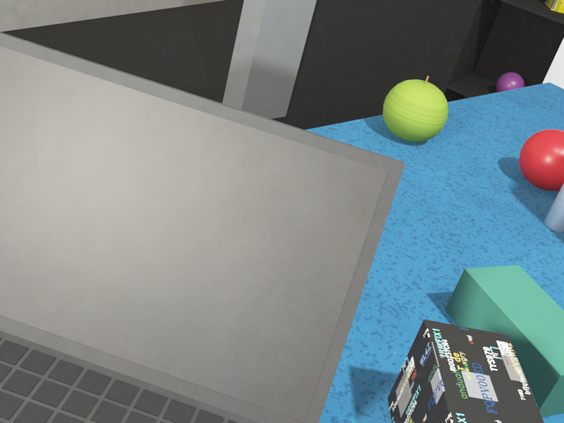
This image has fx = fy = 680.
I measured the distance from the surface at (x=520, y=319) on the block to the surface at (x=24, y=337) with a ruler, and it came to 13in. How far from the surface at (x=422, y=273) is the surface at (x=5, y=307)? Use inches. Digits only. 13.2
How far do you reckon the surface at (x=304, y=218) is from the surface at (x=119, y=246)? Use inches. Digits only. 4.3
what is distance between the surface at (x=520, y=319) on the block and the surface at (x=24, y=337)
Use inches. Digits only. 13
